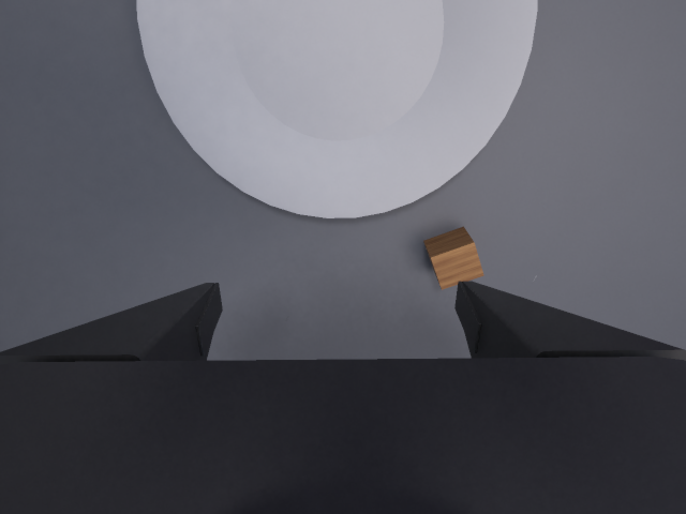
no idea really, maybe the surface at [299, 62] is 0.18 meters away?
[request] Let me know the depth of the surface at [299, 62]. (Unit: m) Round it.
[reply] Somewhere near 0.21 meters.
